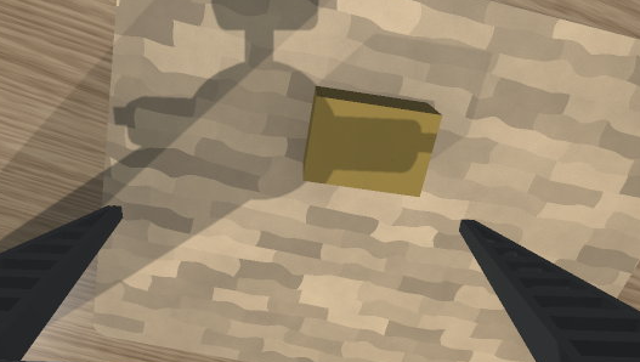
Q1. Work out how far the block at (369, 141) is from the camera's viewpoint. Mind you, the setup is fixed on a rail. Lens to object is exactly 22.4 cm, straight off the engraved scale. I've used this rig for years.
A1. 22.4 cm

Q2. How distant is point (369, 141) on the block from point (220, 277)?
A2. ~15 cm

